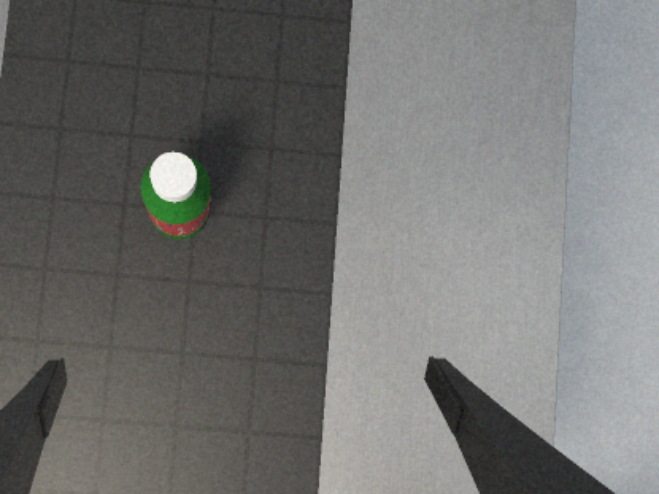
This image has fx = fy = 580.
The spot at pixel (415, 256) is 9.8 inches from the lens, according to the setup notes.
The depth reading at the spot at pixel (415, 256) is 9.8 inches.
